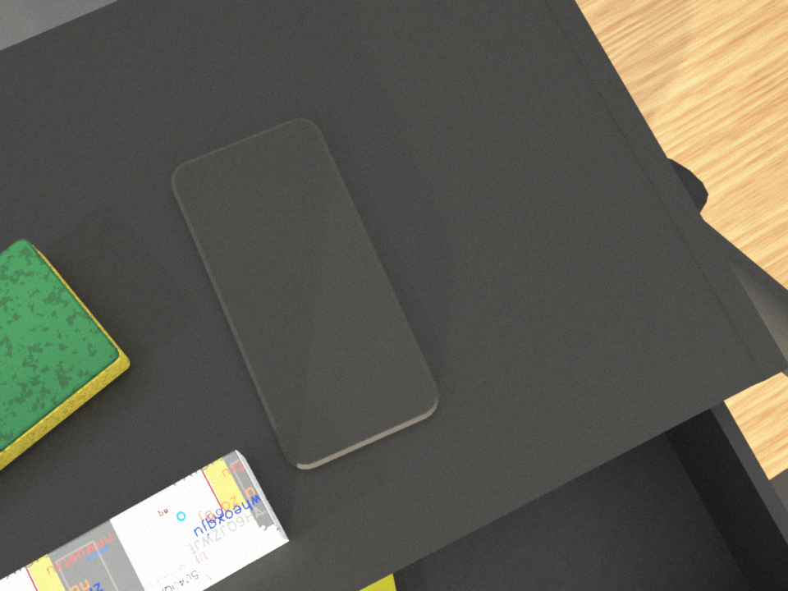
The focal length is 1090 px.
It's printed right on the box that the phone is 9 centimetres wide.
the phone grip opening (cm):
9
